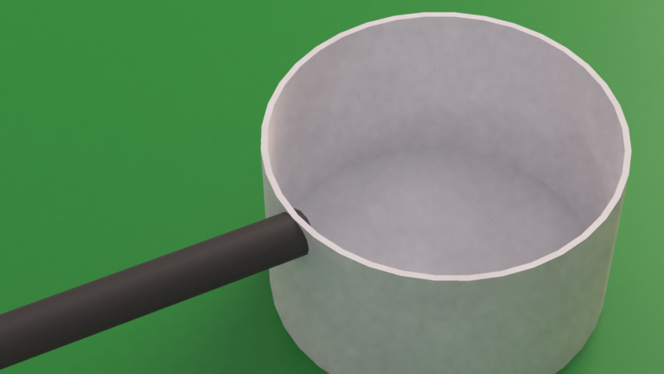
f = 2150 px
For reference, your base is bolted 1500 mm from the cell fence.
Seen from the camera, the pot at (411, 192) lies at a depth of 1086 mm.
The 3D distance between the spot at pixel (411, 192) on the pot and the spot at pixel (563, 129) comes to 85 mm.
